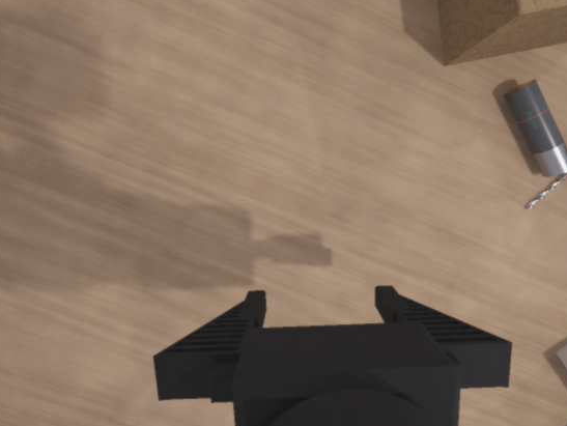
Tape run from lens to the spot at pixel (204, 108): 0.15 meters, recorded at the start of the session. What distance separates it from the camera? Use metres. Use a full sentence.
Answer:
Relative to the camera, the spot at pixel (204, 108) sits at a depth of 0.15 meters.
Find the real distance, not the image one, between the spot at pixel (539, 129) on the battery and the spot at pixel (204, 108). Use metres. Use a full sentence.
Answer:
The vector from the spot at pixel (539, 129) on the battery to the spot at pixel (204, 108) has a length of 0.171 meters.
